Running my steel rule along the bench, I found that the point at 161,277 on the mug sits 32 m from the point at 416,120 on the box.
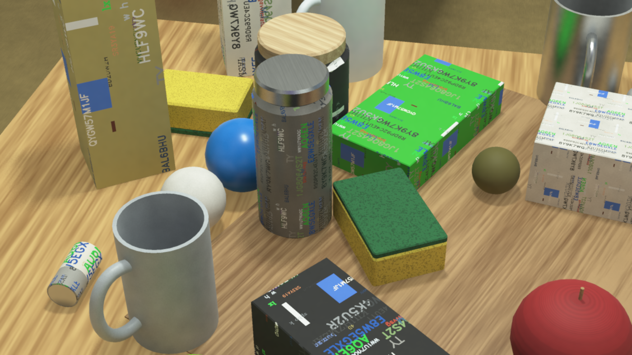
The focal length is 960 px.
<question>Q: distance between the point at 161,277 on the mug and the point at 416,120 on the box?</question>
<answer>I think there's been a mix-up: it looks like 32 cm, not 32 m.</answer>
